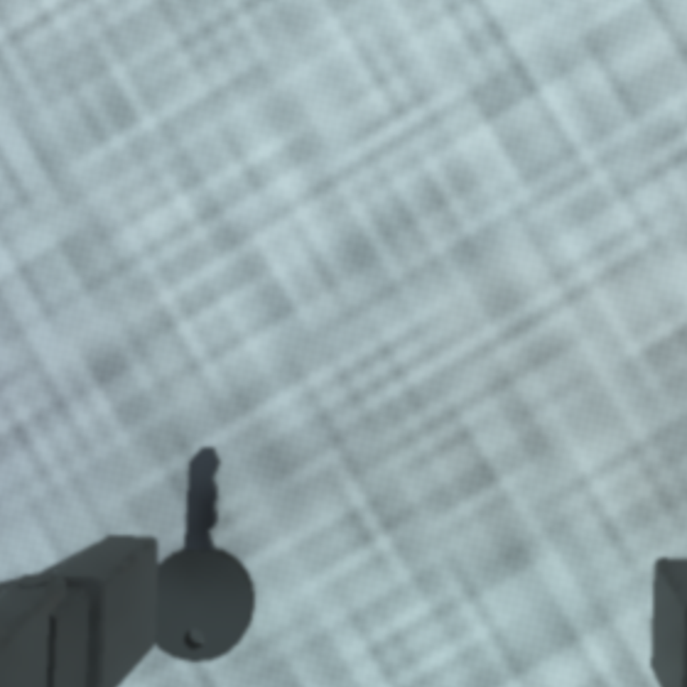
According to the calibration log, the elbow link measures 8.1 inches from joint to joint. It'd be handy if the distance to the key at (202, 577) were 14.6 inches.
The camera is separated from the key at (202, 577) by 6.3 inches.
